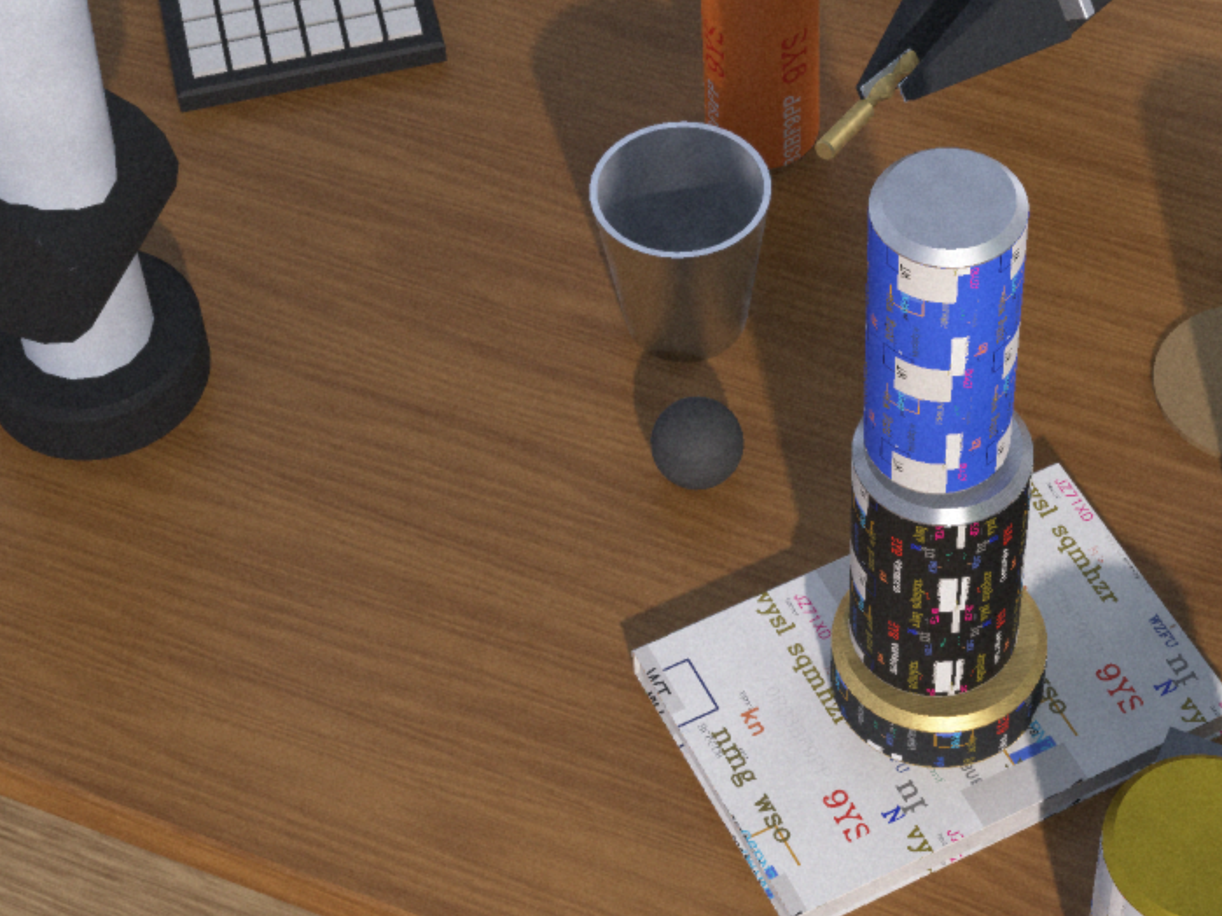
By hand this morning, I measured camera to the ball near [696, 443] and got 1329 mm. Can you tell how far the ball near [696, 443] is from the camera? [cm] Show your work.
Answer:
Distance ≈ 132.9 cm (from the question)
Answer: 132.9 cm
